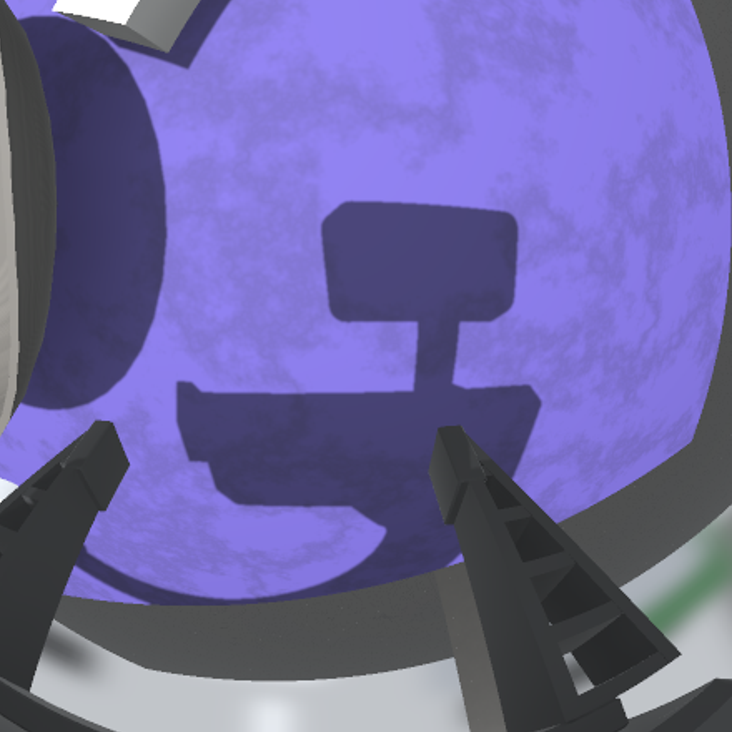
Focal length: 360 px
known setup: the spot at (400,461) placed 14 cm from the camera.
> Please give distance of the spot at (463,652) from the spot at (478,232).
approximately 145.3 cm
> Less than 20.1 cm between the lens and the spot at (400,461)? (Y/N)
Y
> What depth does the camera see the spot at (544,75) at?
approximately 7.4 cm
